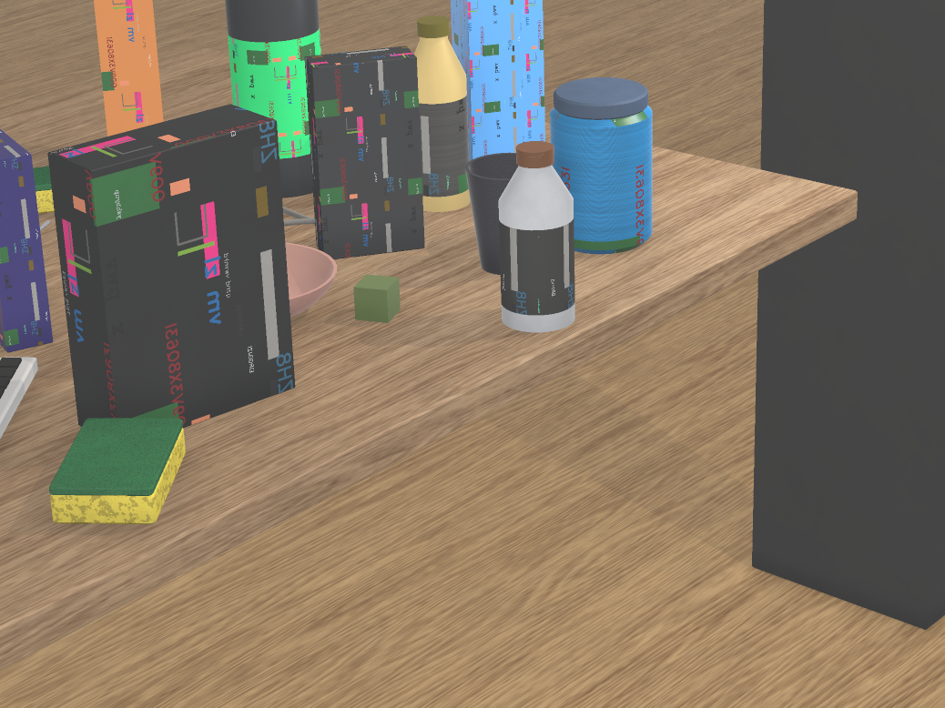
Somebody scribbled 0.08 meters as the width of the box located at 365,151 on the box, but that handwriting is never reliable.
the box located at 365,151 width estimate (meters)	0.1
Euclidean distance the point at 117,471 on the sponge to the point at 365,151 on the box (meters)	0.5
